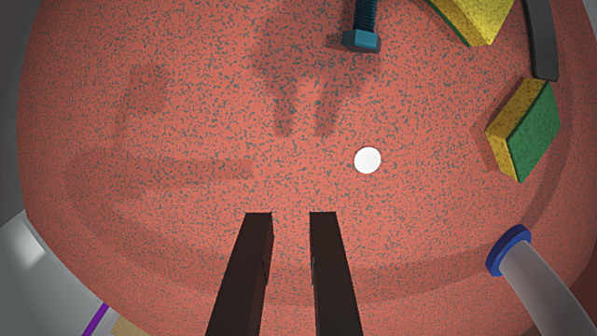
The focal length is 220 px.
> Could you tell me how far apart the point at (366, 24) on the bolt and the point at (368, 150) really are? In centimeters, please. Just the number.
9.7
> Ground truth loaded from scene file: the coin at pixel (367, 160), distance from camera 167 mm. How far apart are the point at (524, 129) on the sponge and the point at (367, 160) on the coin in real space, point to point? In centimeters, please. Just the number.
14.8
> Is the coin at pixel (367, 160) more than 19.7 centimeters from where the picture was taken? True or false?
False
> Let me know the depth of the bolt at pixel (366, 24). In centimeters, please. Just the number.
11.7
